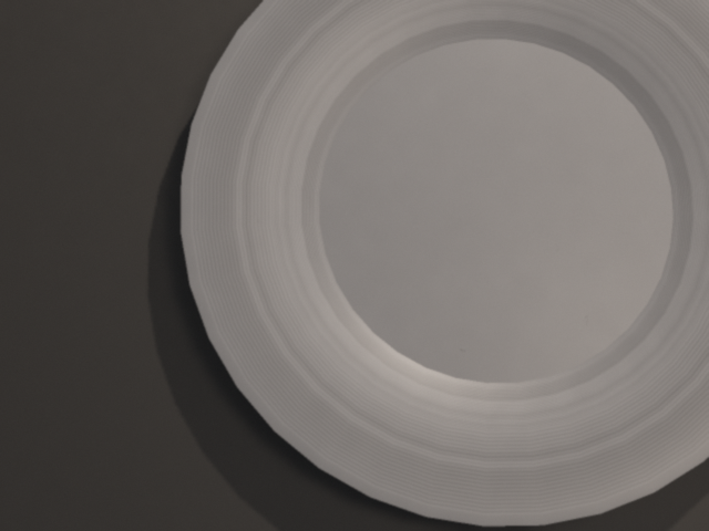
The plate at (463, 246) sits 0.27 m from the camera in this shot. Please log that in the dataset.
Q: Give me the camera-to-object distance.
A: 0.27 m.
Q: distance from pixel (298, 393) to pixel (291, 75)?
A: Approx. 0.08 m.
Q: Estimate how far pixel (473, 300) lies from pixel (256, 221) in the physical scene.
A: Approx. 0.057 m.
